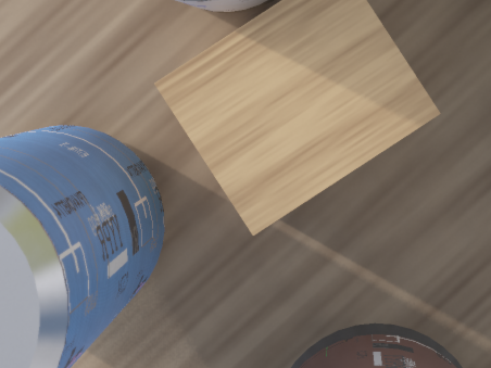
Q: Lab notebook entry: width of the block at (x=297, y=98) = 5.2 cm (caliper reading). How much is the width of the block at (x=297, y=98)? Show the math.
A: True span ≈ 5.2 cm (given)
There's nothing to calculate: the width is 5.2 cm.
